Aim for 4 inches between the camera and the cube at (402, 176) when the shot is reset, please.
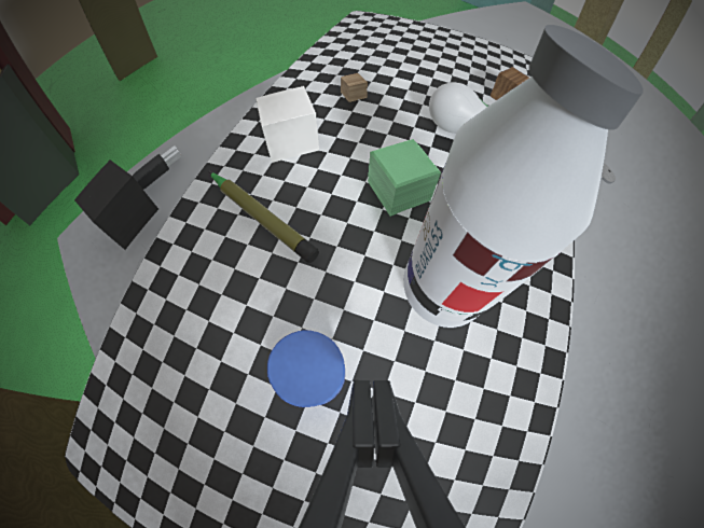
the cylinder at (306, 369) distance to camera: 5.8 inches
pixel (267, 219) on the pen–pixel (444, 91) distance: 6.6 inches
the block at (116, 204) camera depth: 6.9 inches
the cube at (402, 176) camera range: 7.2 inches
